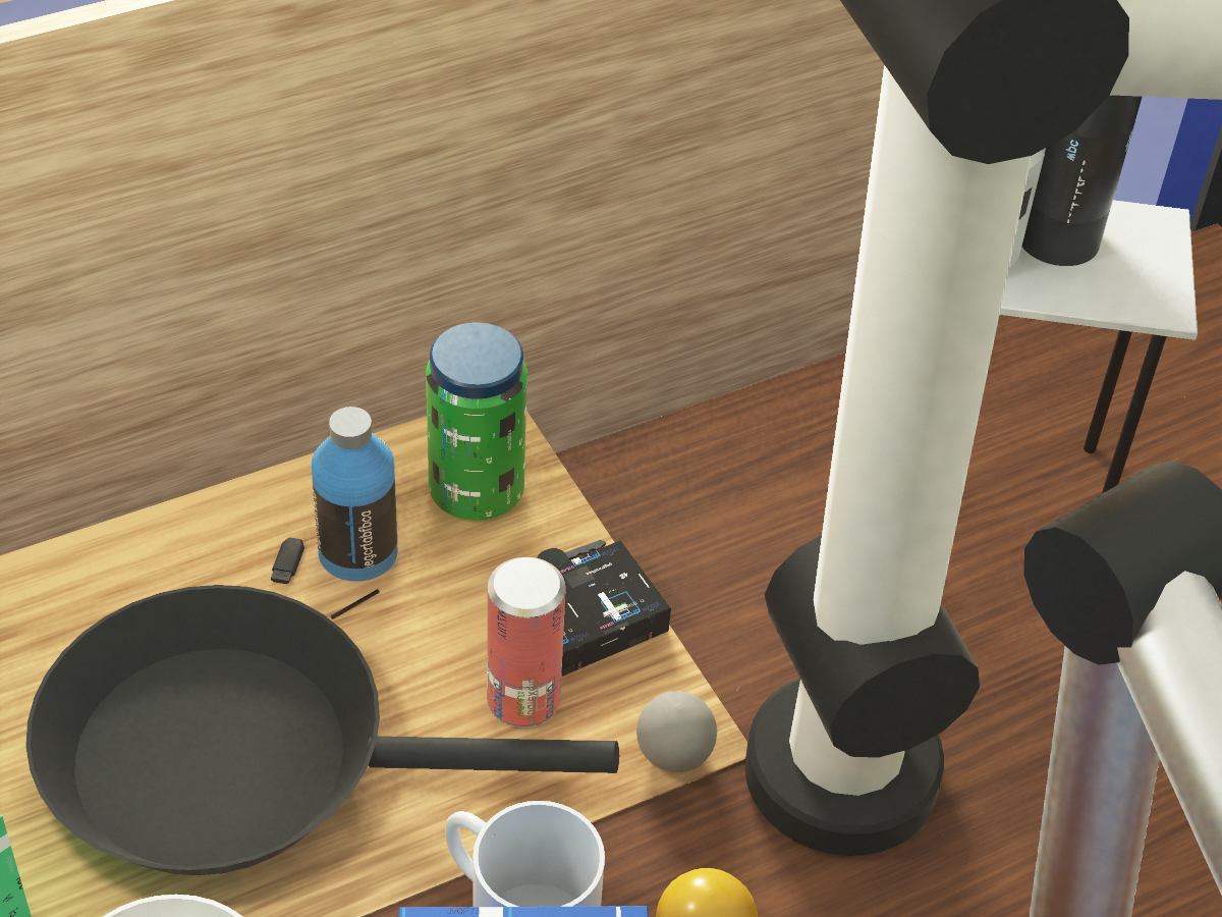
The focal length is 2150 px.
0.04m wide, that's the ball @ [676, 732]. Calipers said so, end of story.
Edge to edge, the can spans 0.04m.
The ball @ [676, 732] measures 0.04m across.
